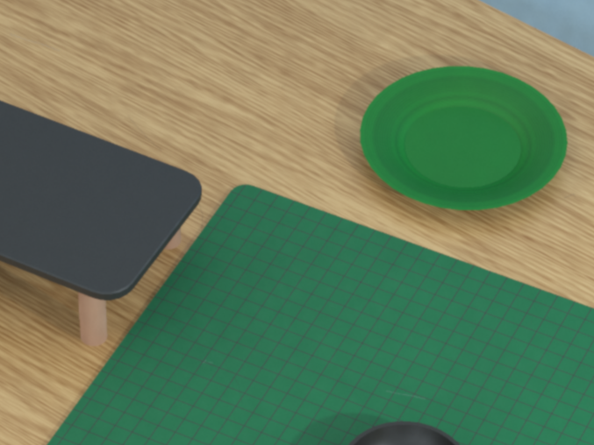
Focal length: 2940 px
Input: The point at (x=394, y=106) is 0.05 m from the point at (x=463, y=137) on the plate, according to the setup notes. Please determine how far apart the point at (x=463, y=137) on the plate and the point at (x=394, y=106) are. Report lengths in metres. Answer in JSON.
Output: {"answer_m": 0.05}
